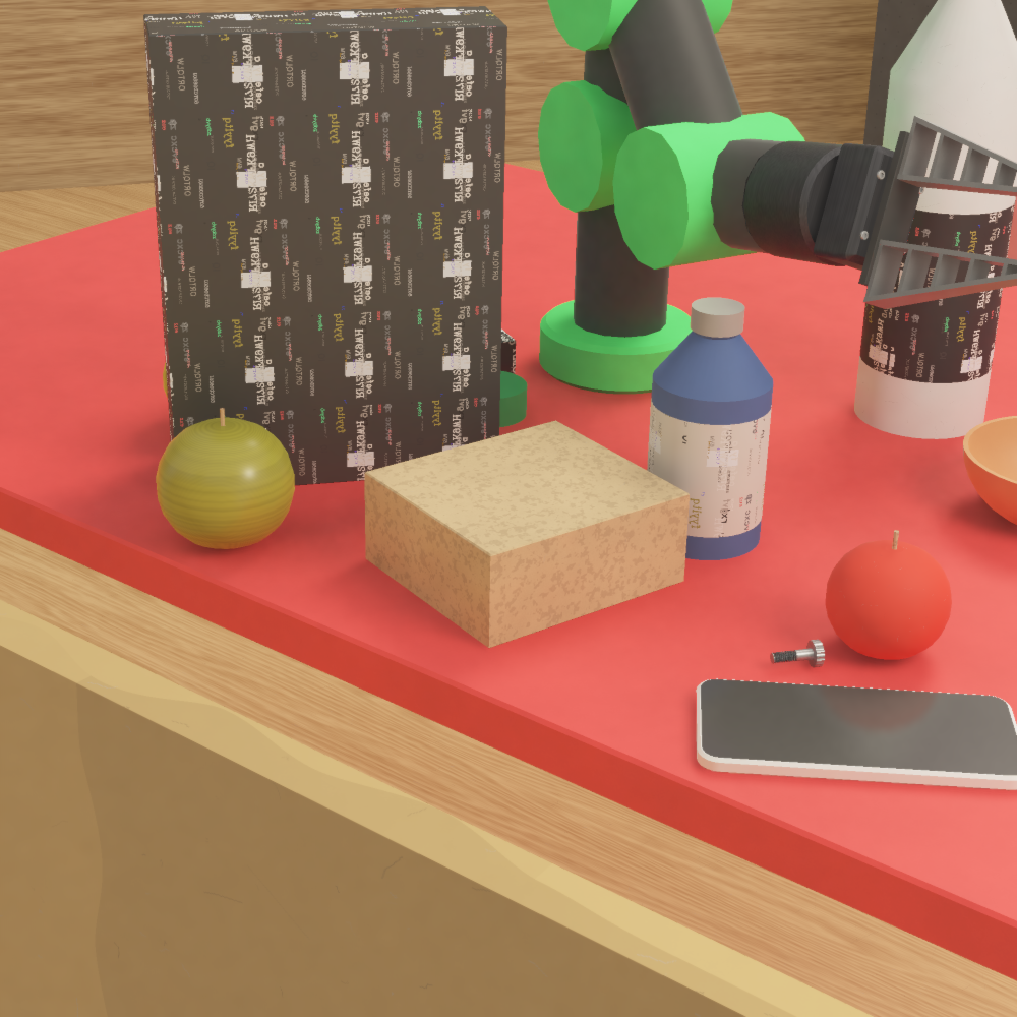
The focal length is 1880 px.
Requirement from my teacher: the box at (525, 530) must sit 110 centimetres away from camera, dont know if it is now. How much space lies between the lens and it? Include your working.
Actual span: about 17.4 cm
Opposite edges: (384, 571), (683, 490)
Span in the image = sqrt((683 - 384)^2 + (571 - 490)^2) = 310 px
Distance from the camera = focal length * actual span / span in the image = 1880 * 17.4 / 310 = 105.5 cm
